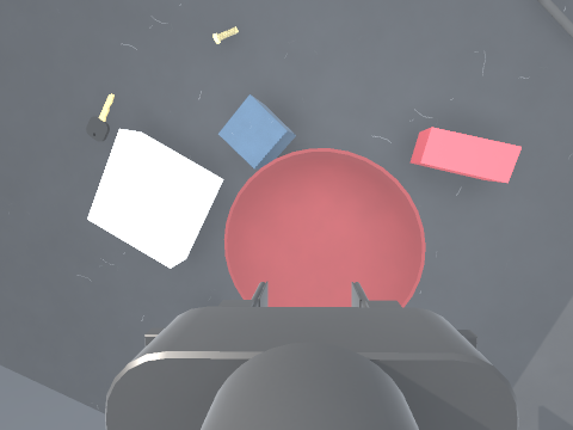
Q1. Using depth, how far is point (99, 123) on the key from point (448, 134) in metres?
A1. 0.386 m

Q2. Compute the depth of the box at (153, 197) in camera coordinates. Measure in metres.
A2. 0.32 m

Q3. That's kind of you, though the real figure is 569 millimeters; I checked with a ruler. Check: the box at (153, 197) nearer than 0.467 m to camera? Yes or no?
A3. No

